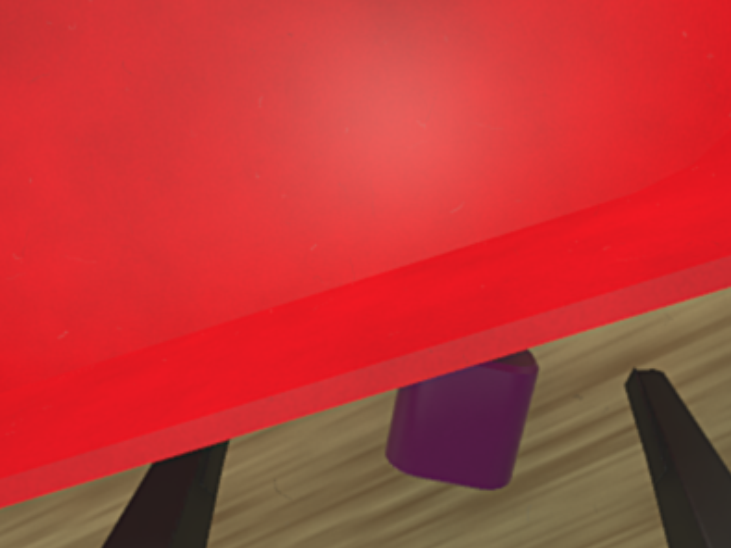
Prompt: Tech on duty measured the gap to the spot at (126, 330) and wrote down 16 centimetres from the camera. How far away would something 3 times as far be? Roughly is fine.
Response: 48 centimetres

